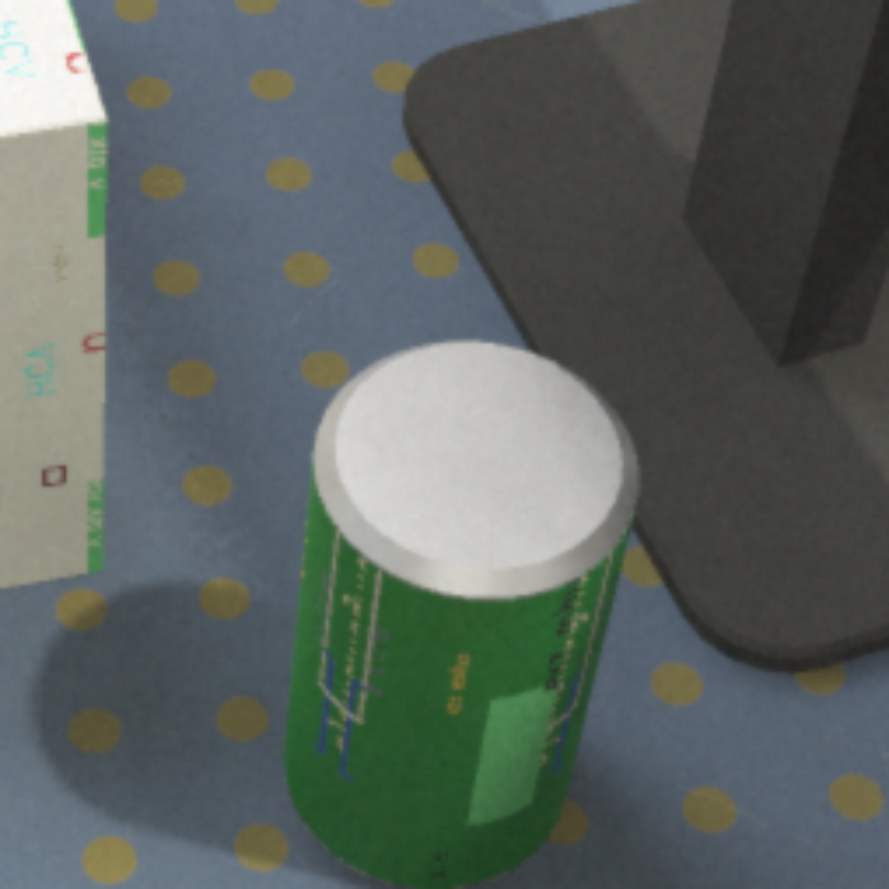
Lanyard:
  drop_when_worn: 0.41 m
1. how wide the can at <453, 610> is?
about 0.064 m
